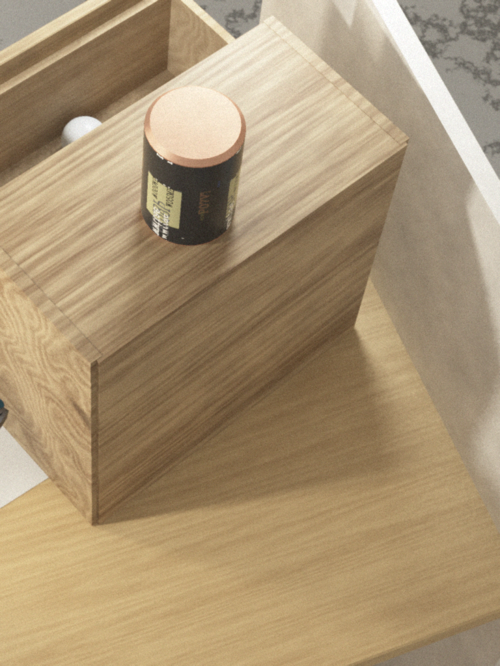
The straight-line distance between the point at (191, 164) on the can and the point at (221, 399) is 33.8 cm.
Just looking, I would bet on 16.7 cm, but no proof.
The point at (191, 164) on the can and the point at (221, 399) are 33.8 cm apart.
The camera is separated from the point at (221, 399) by 134.7 cm.
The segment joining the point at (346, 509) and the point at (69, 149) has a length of 43.6 cm.
